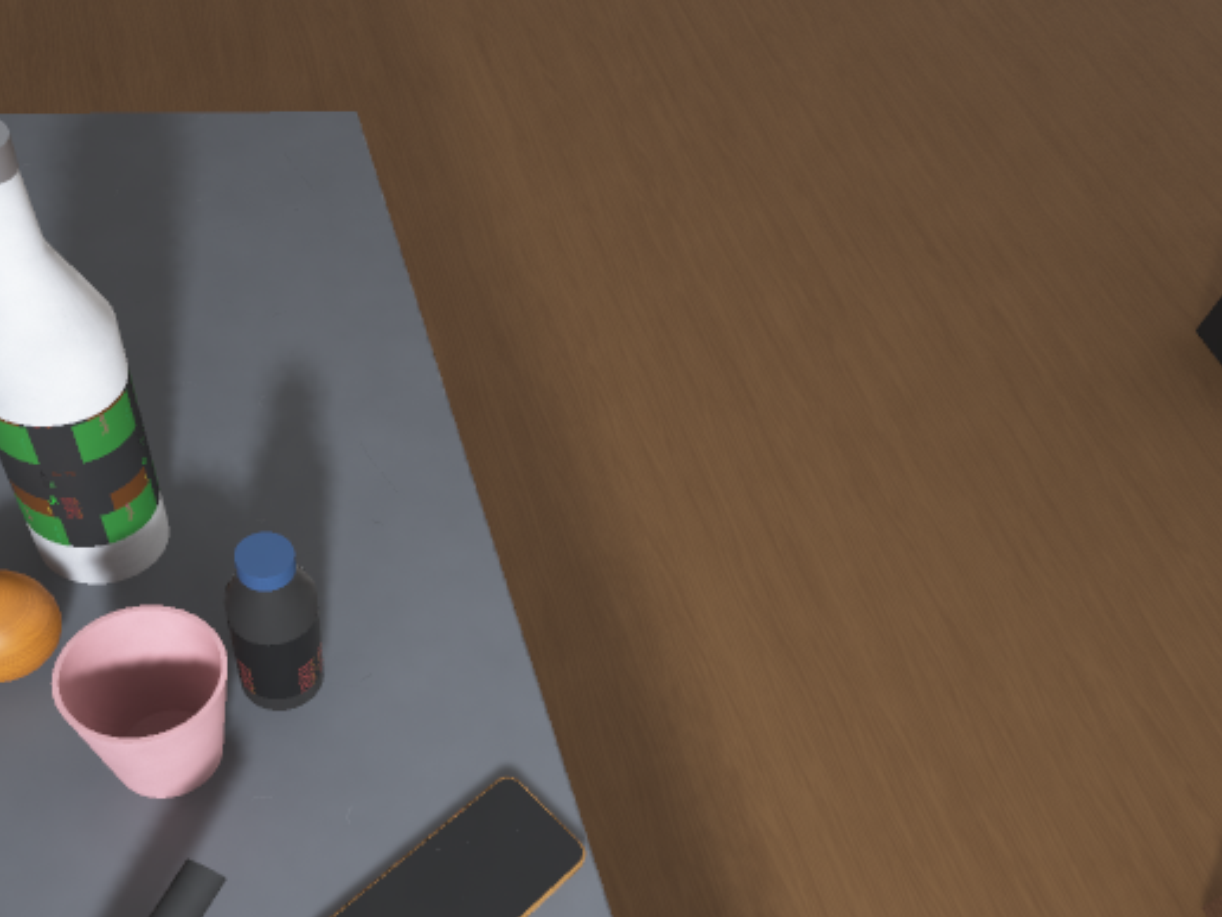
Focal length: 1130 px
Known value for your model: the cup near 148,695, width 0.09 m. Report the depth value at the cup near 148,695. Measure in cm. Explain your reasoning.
Real size ~ 9.0 cm, as given
Edge pixels: (93, 624), (218, 761)
Apparent size = sqrt((218 - 93)**2 + (761 - 624)**2) = 185 px
Depth = focal length * real size / apparent size = 1130 * 9.0 / 185 = 55.0 cm
